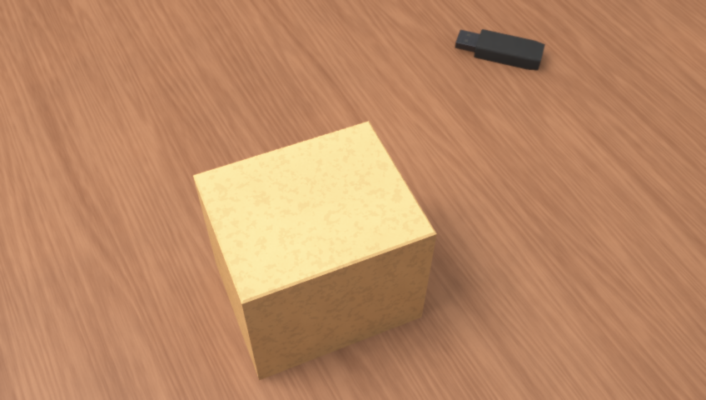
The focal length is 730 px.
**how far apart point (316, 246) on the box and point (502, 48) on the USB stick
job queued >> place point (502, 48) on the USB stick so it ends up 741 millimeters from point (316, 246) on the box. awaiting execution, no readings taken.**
206 millimeters

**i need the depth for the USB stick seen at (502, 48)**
411 millimeters

